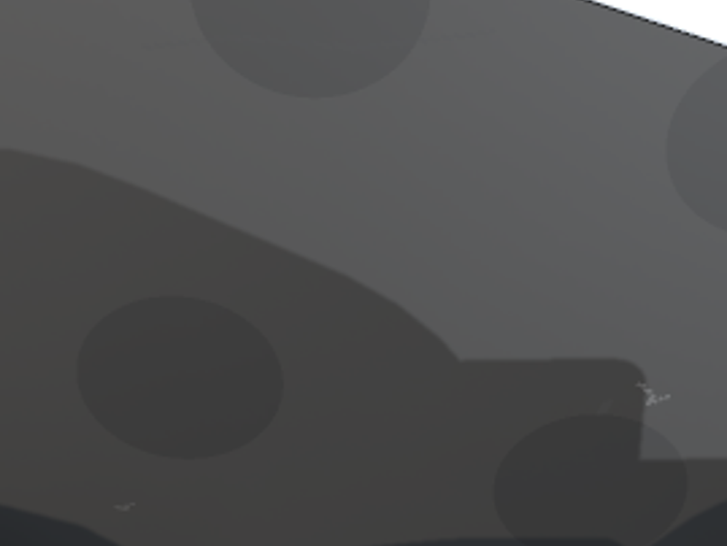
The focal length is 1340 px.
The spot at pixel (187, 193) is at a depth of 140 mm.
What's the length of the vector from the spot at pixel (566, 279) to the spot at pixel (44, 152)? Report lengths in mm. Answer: 56
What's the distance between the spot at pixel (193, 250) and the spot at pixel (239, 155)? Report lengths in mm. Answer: 13
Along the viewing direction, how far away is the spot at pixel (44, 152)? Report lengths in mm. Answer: 138
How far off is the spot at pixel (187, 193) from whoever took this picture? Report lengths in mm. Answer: 140
